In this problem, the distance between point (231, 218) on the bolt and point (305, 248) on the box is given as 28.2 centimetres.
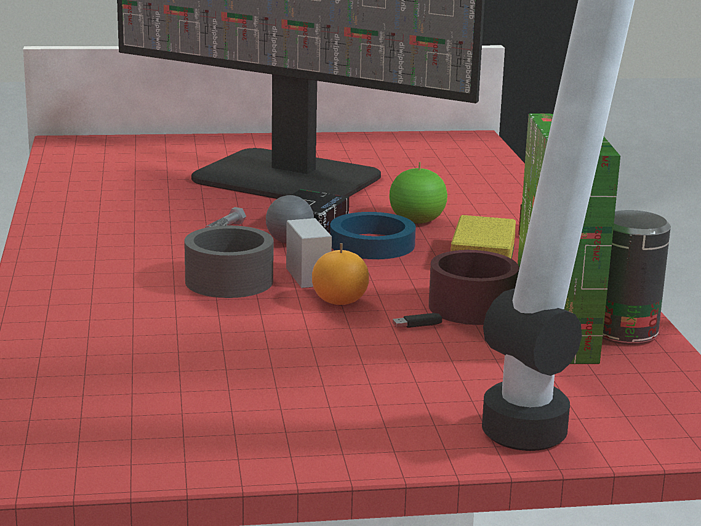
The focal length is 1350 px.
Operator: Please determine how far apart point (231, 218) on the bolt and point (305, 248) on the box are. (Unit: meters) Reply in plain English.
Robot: 0.282 m
